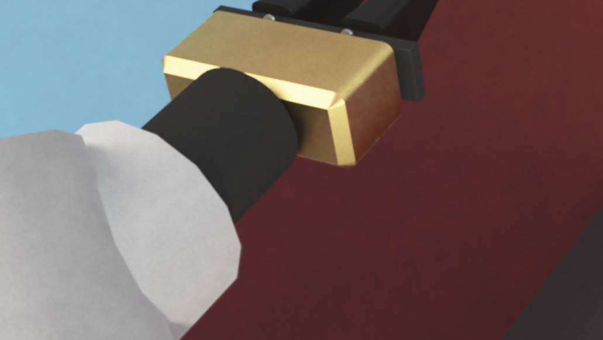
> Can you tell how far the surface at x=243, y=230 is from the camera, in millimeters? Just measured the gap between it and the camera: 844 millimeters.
844 millimeters
